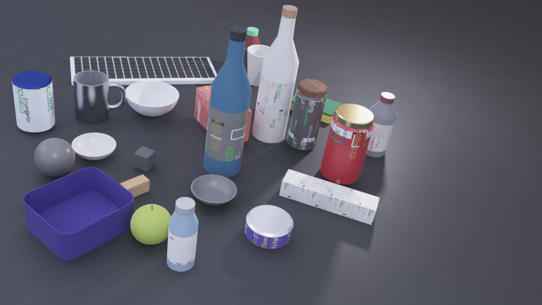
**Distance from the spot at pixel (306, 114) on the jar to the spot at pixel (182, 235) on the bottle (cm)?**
The spot at pixel (182, 235) on the bottle and the spot at pixel (306, 114) on the jar are 44.6 cm apart.

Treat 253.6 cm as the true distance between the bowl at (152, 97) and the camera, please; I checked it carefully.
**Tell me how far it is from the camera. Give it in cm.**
In camera coordinates, the bowl at (152, 97) has a depth of 253.6 cm.

